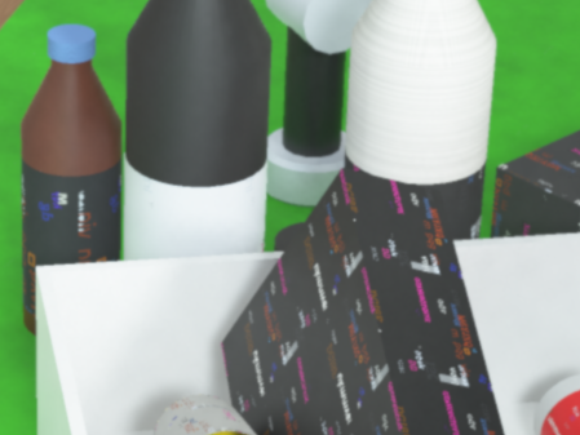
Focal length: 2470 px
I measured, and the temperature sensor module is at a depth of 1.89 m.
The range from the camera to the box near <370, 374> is 1.28 m.
